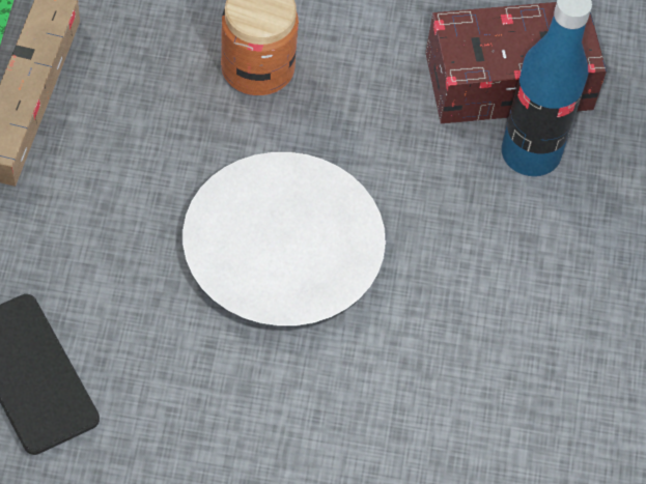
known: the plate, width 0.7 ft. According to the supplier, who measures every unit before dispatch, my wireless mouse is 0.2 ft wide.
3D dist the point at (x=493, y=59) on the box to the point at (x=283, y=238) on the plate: 1 ft
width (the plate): 0.7 ft
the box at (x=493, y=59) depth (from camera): 6.4 ft
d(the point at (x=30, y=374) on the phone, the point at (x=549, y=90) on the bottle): 2 ft
